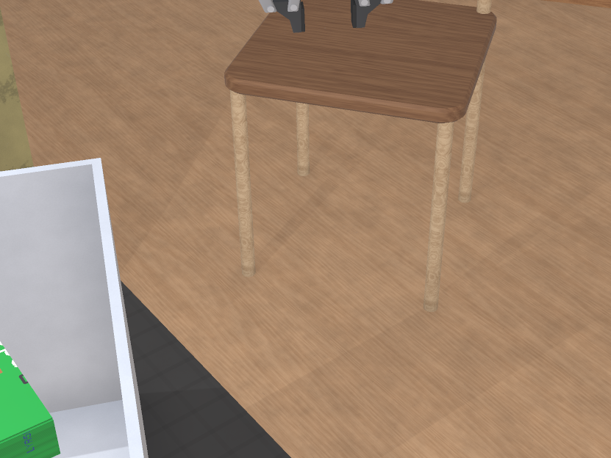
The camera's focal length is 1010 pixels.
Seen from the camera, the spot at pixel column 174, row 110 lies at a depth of 102.6 inches.
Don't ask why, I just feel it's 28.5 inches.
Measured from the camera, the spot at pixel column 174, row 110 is 102.6 inches away.
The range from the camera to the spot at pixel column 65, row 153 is 96.6 inches.
